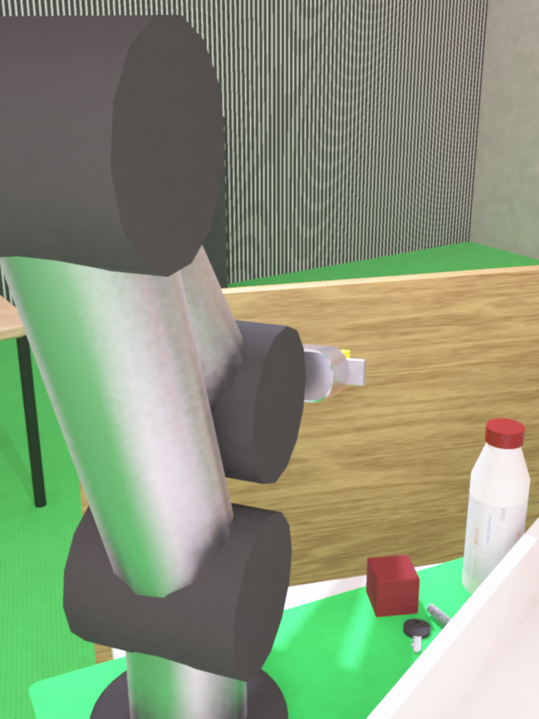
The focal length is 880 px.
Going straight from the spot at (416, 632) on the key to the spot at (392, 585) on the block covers 3.9 centimetres.
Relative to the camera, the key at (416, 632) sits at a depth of 68.6 centimetres.
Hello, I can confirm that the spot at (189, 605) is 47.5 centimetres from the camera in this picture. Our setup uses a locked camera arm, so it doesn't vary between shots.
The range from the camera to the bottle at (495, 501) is 69.7 centimetres.
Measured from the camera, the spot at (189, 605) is 47.5 centimetres away.
